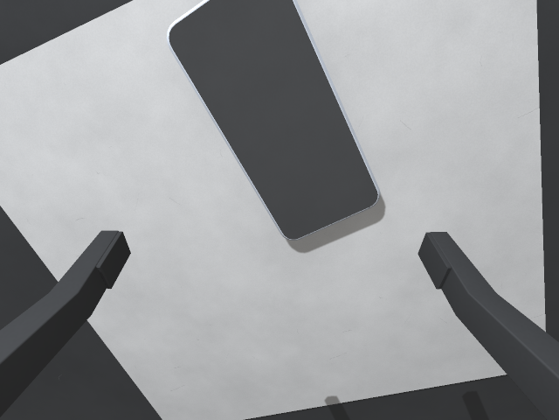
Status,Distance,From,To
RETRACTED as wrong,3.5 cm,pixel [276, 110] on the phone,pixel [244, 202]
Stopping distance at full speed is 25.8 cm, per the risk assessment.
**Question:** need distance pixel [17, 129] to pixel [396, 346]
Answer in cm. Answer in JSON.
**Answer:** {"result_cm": 32.3}

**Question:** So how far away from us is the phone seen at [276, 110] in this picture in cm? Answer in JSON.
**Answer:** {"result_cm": 17.8}

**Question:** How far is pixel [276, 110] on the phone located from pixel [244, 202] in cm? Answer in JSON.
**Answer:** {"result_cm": 6.7}

